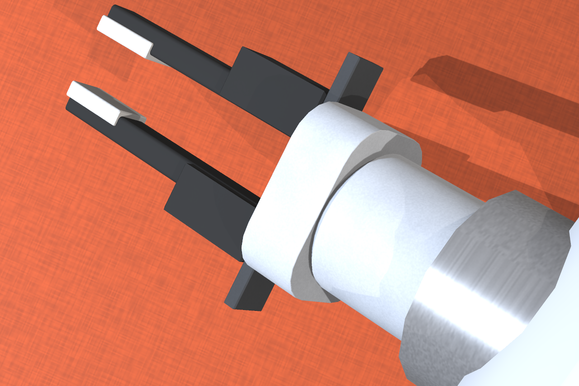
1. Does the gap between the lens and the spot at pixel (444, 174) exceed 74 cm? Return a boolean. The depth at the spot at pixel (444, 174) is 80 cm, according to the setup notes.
True
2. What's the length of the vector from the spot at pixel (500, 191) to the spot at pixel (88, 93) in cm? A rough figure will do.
31
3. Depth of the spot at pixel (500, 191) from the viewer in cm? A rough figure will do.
80
